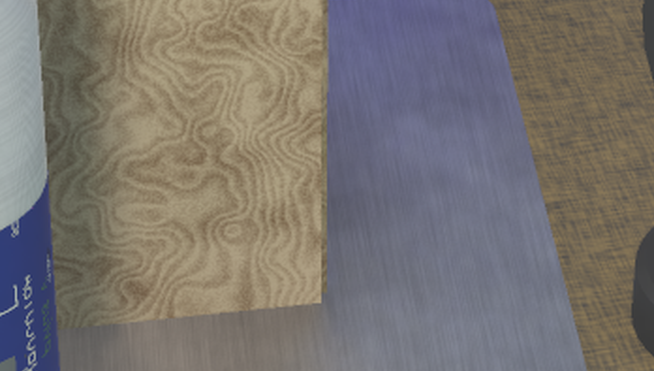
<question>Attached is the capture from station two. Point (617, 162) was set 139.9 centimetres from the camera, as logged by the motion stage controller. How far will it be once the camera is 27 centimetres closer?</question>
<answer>112.9 centimetres</answer>
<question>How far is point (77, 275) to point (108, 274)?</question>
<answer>1.3 centimetres</answer>
